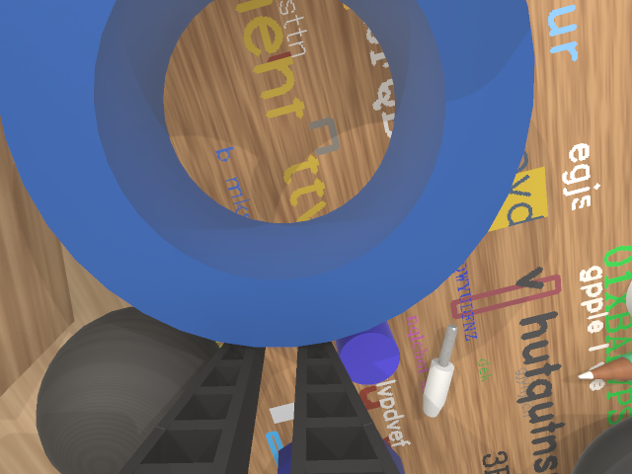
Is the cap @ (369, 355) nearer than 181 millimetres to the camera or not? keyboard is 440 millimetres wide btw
yes
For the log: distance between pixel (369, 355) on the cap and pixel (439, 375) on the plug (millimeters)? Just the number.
44
